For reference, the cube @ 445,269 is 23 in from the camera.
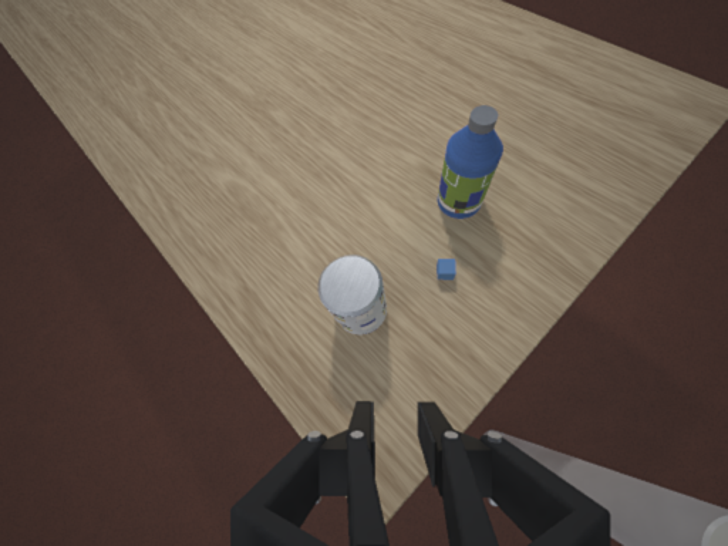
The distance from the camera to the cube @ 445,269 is 23 in.
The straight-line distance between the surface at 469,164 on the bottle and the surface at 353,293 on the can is 11.5 in.
